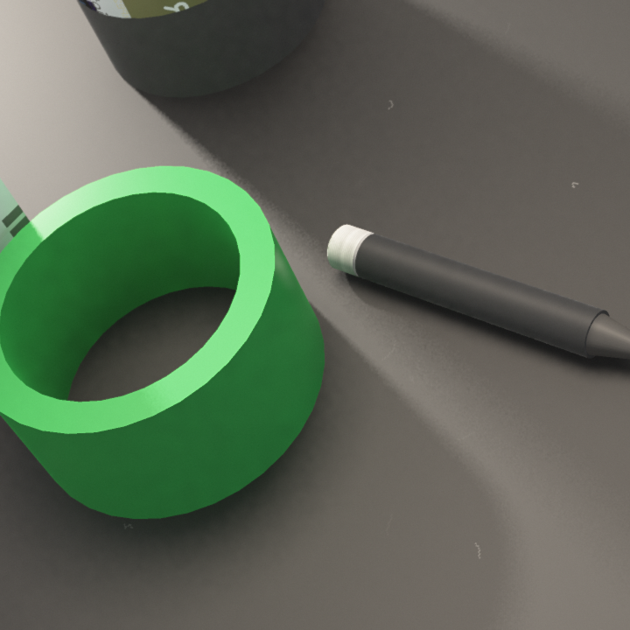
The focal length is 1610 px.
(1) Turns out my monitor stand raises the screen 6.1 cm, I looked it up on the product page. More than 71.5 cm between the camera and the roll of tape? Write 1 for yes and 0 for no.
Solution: 0
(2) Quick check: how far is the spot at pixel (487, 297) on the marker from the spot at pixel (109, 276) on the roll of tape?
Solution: 12.5 cm or so.
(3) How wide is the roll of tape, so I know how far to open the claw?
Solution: The roll of tape: about 9.2 cm.
